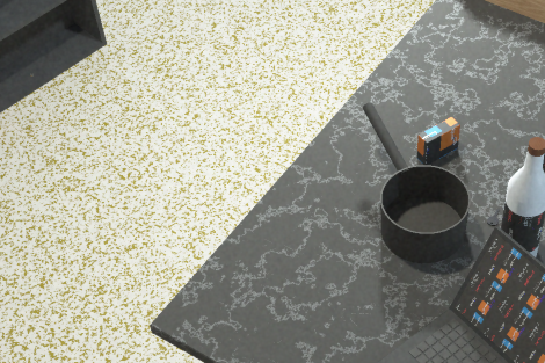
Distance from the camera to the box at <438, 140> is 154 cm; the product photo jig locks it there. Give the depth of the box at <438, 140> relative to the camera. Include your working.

Depth ~ 154.0 cm (as stated)
Answer: 154.0 cm
